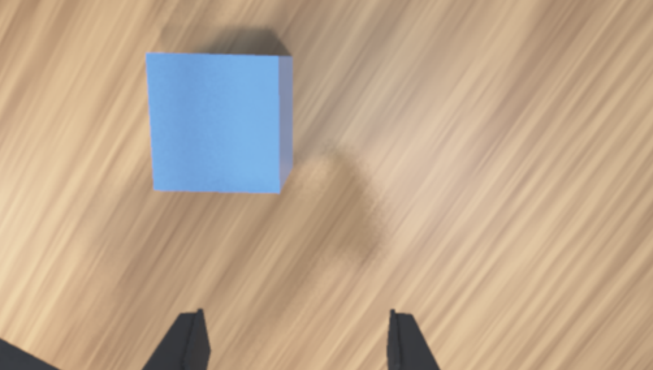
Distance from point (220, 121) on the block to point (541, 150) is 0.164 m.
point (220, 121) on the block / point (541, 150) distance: 0.164 m
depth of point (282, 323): 0.323 m
